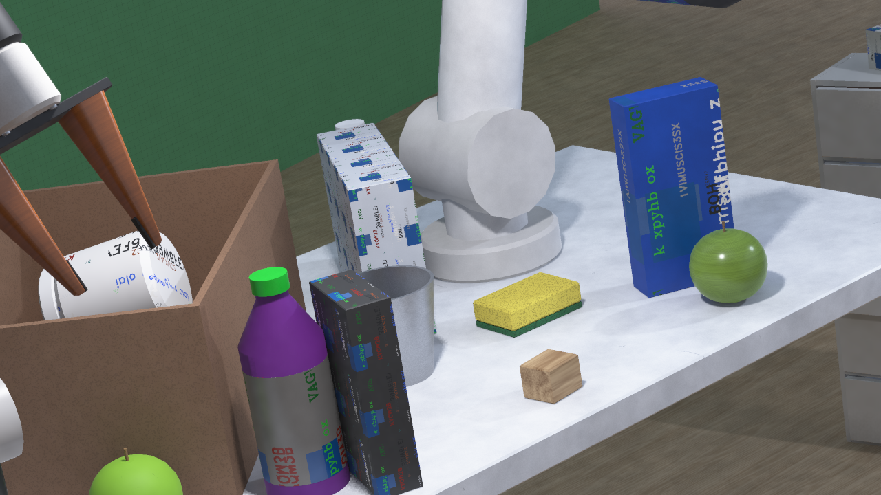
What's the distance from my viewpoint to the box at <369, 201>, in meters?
1.93 metres
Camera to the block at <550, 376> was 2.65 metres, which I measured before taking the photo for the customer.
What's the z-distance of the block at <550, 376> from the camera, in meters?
2.65 metres
